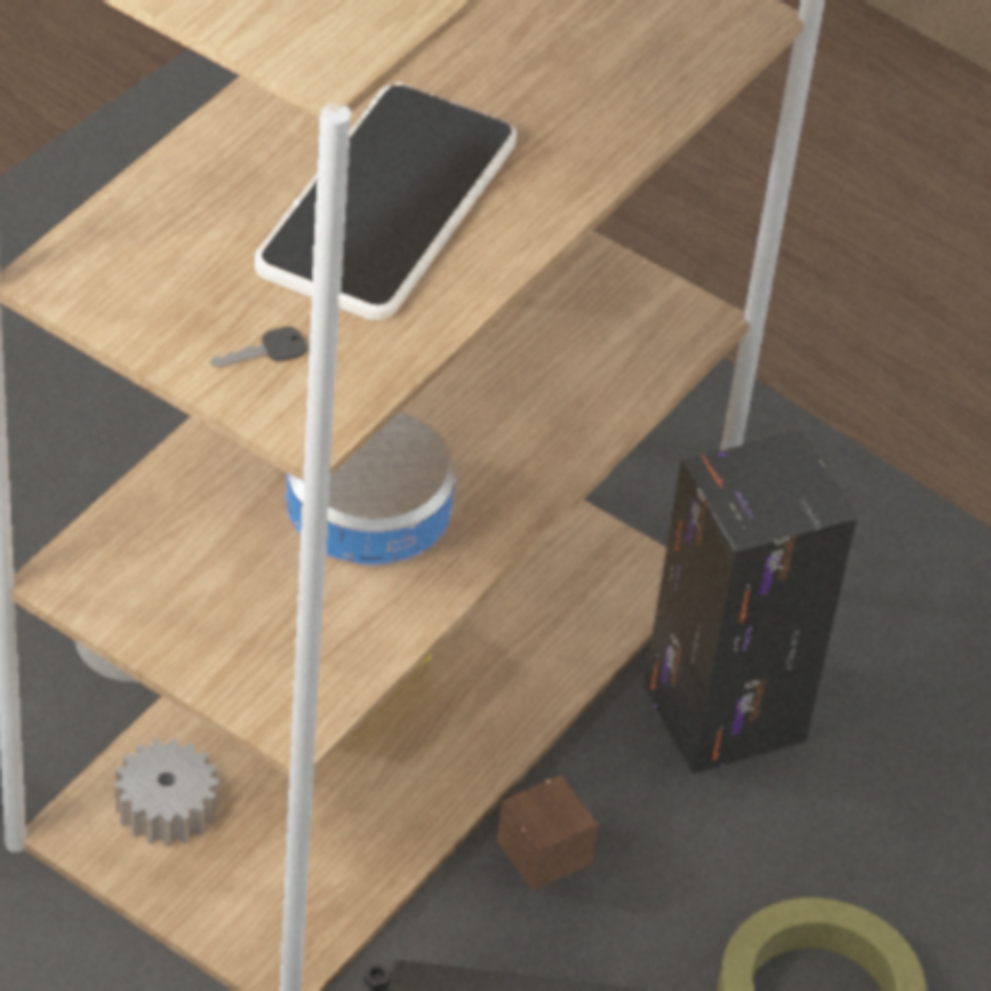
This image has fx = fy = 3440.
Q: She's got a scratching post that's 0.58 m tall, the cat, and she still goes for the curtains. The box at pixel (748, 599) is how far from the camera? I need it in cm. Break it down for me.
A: Physical span ~ 9.7 cm
Opposite edges: (659, 587), (832, 616)
Span in pixels = sqrt((832 - 659)**2 + (616 - 587)**2) = 175 px
Distance = focal length * physical span / span in pixels = 3440 * 9.7 / 175 = 190.7 cm
